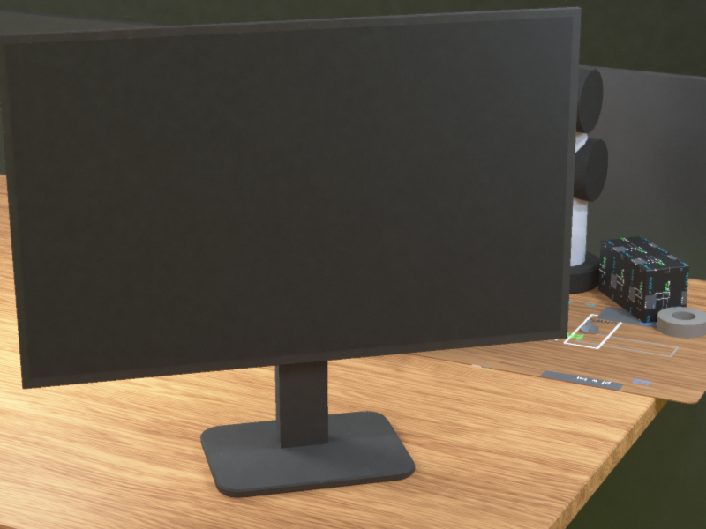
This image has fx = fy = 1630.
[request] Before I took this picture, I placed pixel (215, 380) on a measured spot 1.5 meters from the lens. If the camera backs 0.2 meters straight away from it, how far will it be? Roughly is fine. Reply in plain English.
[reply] That comes to 1.7 meters.
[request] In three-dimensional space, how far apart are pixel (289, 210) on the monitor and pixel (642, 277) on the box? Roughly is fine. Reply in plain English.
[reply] I get 0.5 meters.
